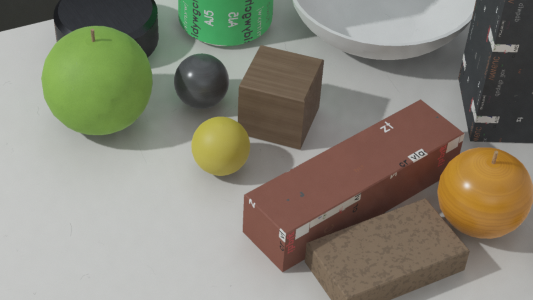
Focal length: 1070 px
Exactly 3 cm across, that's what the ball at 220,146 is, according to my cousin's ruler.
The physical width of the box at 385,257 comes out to 4 cm.
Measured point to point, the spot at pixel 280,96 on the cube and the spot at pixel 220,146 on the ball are 4 cm apart.
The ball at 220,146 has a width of 3 cm.
